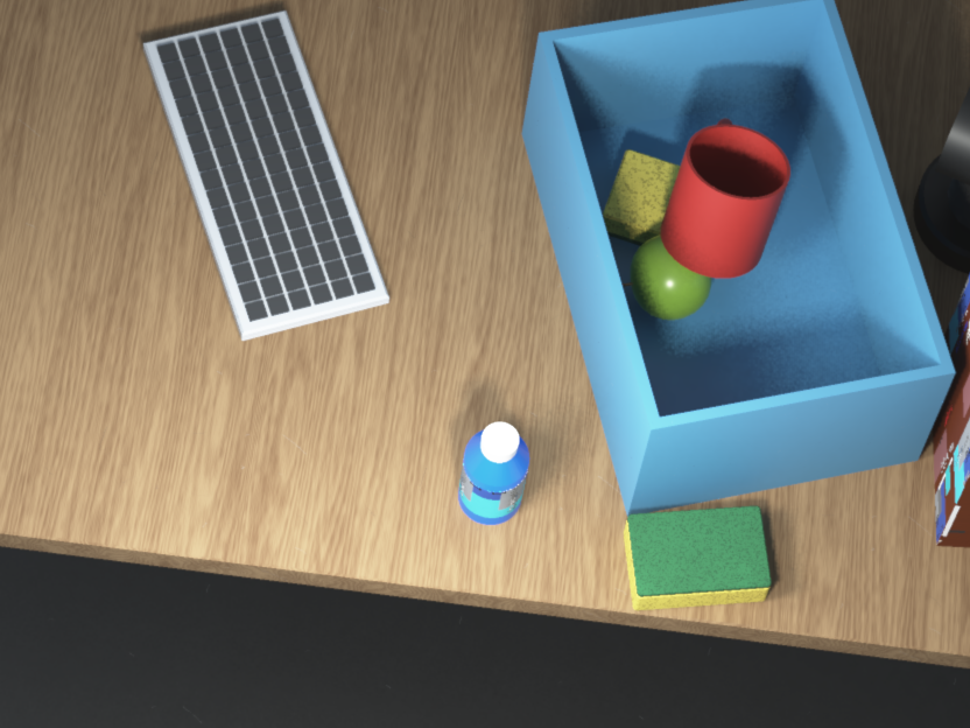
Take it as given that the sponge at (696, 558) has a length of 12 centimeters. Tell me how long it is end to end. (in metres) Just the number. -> 0.12
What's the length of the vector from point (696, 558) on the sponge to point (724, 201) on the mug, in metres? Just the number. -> 0.31
